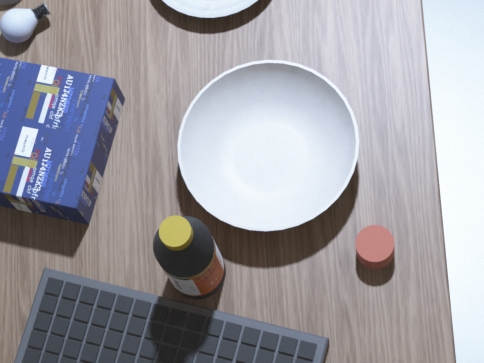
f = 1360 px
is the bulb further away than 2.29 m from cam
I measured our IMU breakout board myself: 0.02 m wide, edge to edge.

no

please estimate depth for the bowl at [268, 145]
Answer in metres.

1.42 m

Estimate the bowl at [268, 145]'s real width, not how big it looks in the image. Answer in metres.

0.18 m

